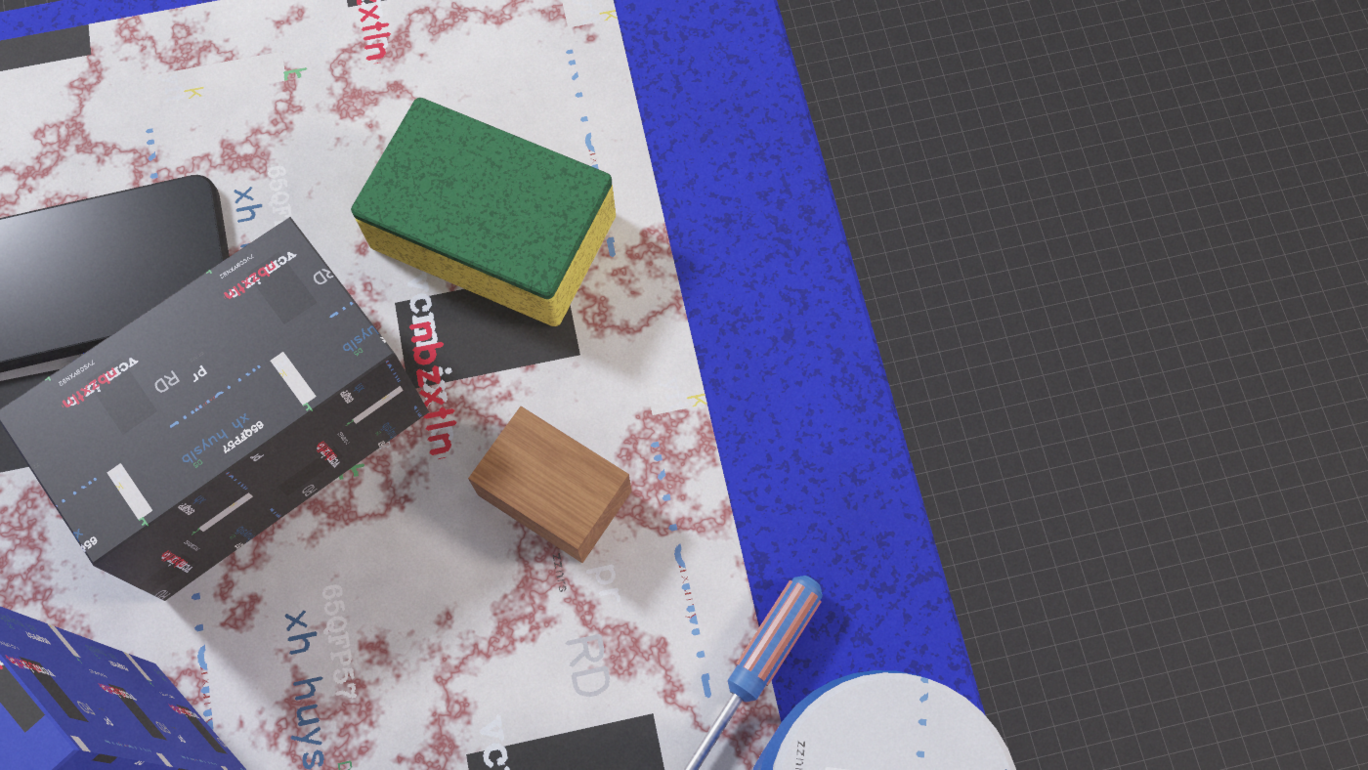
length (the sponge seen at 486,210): 3.9 inches.
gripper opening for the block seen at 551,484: 1.5 inches.
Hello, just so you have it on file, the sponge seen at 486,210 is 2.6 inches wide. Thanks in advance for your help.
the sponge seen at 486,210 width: 2.6 inches.
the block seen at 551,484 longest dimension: 2.1 inches.
